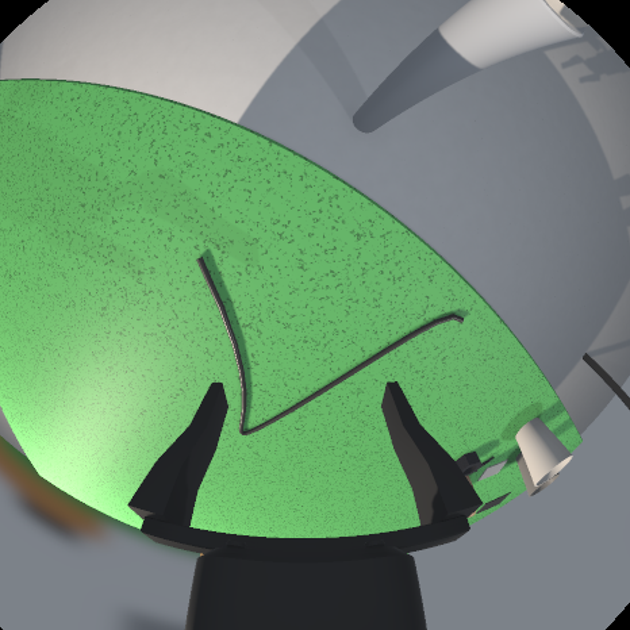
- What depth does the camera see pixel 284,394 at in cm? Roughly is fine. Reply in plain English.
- Roughly 21 centimetres from the viewpoint.
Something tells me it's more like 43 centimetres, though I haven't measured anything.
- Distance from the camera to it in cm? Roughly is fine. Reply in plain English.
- Its depth is about 21 centimetres.
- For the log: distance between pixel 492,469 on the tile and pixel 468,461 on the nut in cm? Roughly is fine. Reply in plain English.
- ~15 centimetres
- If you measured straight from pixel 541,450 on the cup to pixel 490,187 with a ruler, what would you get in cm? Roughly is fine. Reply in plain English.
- I get 101 centimetres.
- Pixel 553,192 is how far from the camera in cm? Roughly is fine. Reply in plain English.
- The depth is 81 centimetres.
